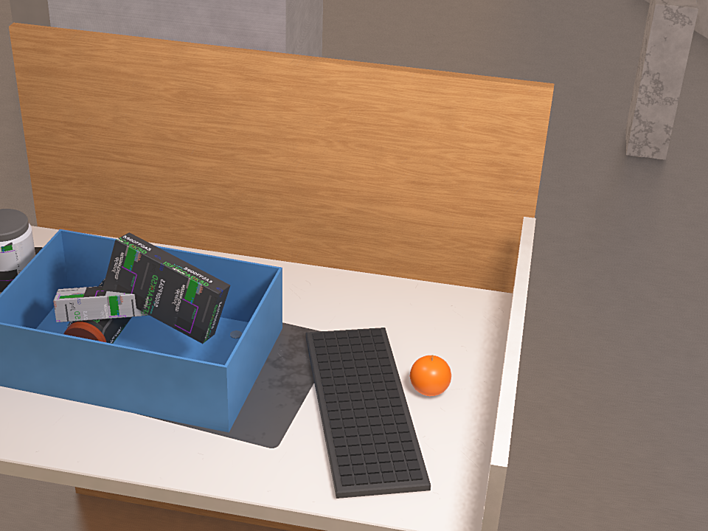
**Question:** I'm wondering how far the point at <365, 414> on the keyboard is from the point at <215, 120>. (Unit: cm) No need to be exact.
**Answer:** 69 cm

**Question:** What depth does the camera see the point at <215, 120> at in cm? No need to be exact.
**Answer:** 202 cm

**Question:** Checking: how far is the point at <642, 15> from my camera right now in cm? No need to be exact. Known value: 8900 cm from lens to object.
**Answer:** About 548 cm, going by the photo. Is 8900 cm a typo?

